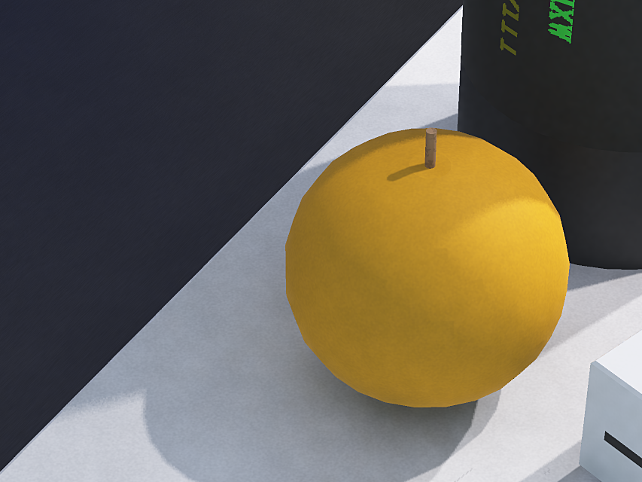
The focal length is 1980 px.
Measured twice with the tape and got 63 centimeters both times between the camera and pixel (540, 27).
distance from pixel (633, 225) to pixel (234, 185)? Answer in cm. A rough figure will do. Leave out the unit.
134

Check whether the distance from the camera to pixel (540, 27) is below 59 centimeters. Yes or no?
No

